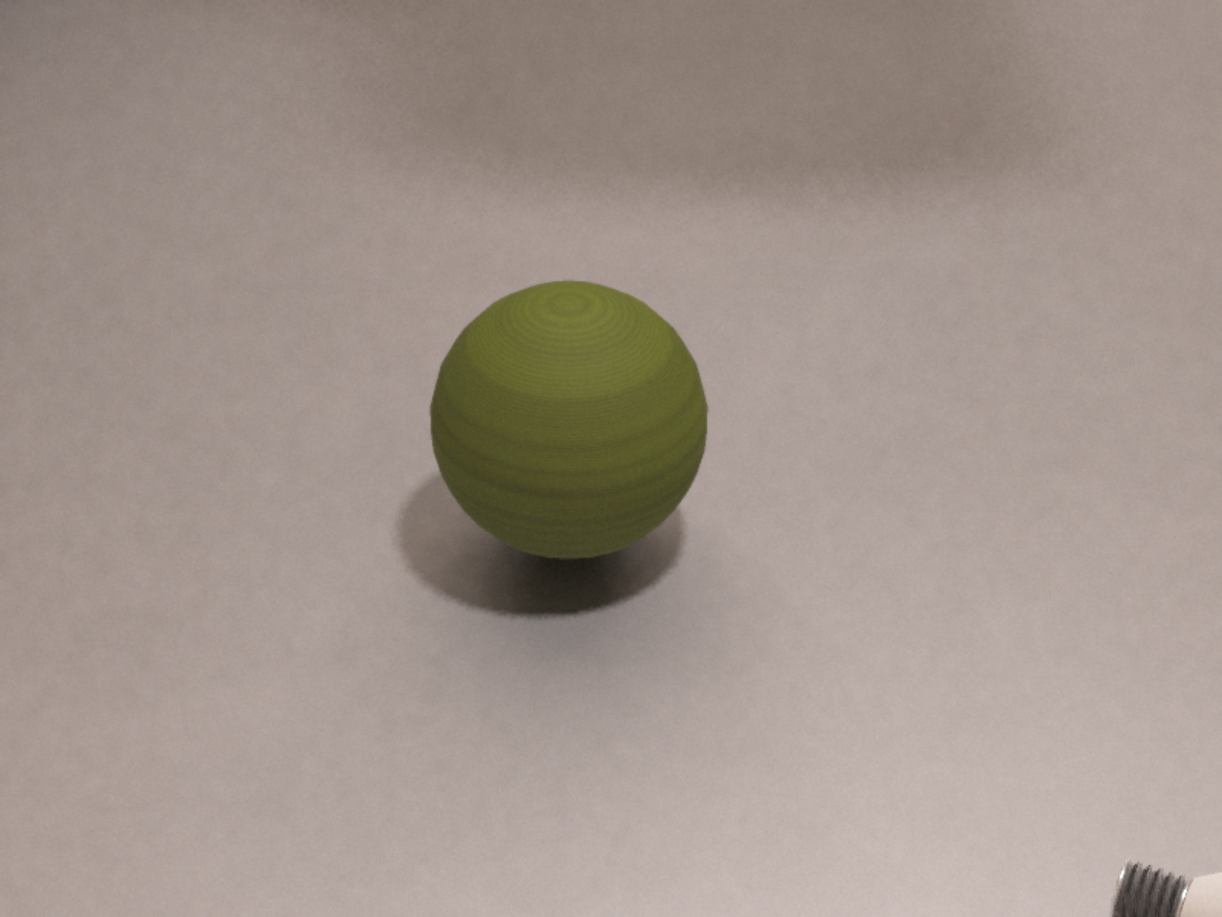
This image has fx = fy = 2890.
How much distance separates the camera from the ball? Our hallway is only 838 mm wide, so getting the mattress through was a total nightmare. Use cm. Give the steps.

True span ≈ 5.5 cm
Edges: (431, 420), (706, 420)
Apparent span = 706 - 431 = 275 px
Depth = focal length × true span / apparent span = 2890 × 5.5 / 275 = 57.8 cm
